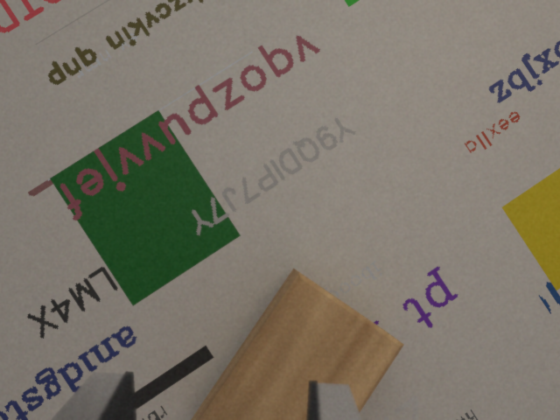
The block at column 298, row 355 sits 144 mm from the camera.
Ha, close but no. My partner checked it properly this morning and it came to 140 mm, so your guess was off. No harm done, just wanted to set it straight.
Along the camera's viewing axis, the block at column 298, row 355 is 140 mm out.
